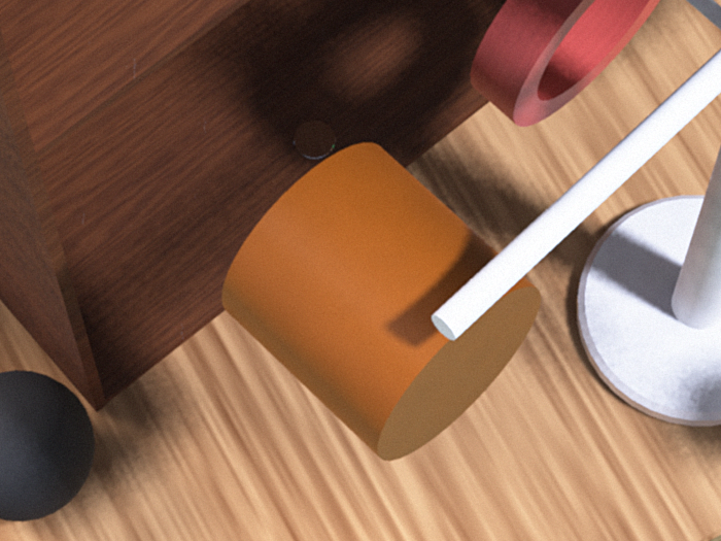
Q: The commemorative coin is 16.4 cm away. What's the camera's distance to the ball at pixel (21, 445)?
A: 114.2 cm
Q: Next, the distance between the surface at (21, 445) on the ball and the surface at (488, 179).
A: 26.4 cm
